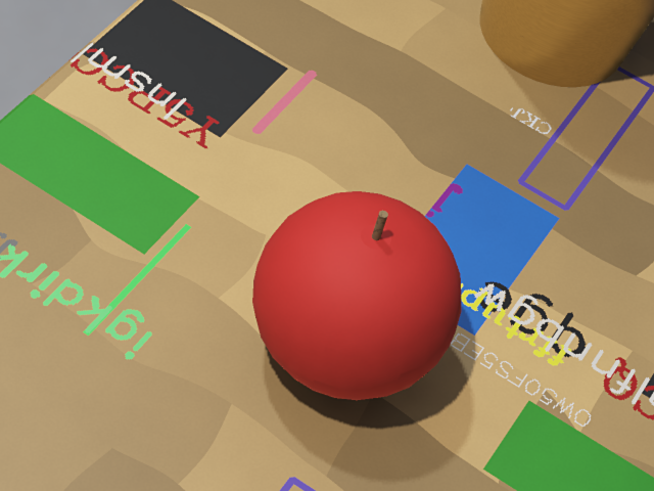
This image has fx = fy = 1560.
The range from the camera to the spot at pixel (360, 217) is 43 cm.
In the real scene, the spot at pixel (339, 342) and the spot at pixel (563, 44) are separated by 16.6 cm, point to point.
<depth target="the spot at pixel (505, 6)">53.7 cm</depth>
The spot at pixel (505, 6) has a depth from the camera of 53.7 cm.
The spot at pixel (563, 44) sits 53.3 cm from the camera.
